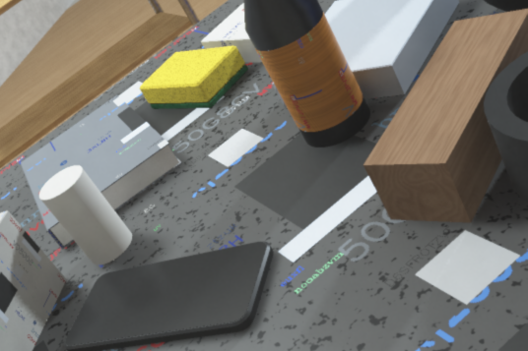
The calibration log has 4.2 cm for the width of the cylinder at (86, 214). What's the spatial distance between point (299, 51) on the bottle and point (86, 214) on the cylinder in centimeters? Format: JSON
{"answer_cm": 22.4}
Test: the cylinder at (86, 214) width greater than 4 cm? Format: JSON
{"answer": true}
